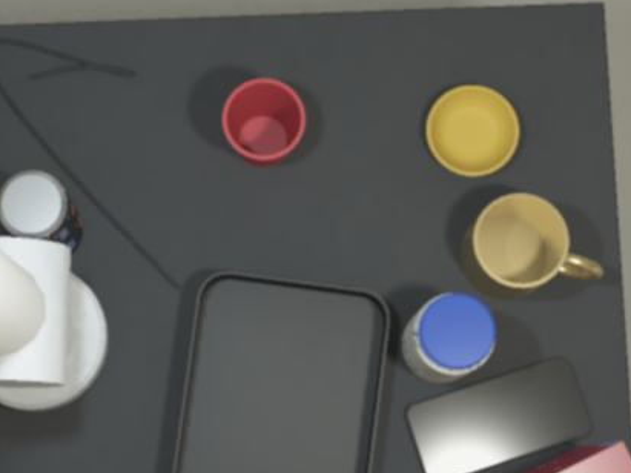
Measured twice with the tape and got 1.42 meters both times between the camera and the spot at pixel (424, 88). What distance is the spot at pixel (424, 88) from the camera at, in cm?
142 centimetres.
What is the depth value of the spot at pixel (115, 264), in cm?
Roughly 139 centimetres.
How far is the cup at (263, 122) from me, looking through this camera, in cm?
Roughly 141 centimetres.
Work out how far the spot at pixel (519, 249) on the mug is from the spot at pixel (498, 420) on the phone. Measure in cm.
Roughly 14 centimetres.
